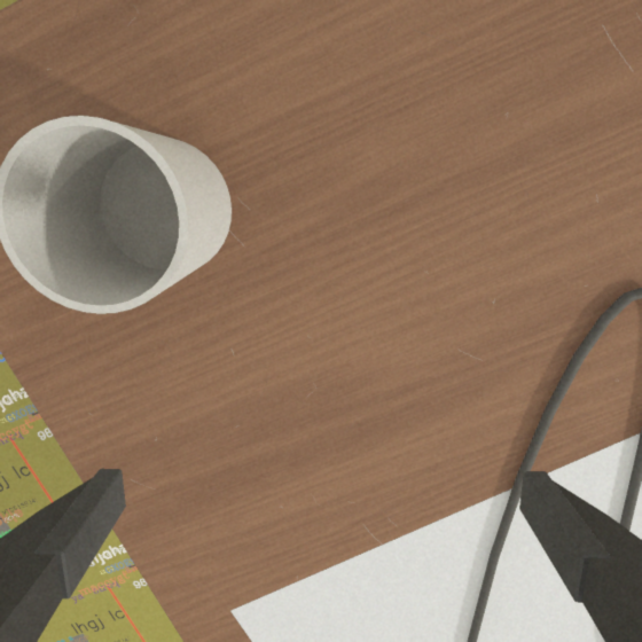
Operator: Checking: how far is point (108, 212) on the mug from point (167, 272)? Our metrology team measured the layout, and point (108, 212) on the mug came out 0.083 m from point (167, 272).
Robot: 0.083 m
